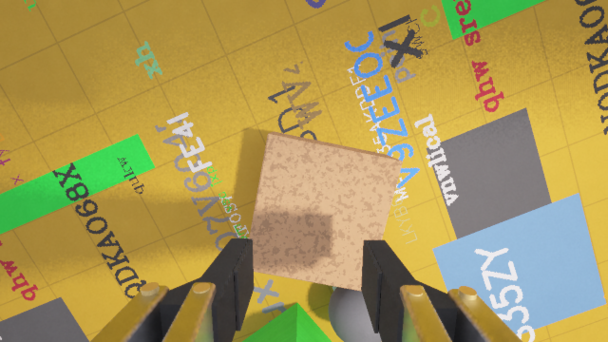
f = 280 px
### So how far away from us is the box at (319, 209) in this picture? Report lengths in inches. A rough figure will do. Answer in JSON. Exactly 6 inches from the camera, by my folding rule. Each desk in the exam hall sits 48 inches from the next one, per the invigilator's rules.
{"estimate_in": 6}

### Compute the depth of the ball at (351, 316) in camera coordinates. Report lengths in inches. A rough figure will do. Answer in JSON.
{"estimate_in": 6}

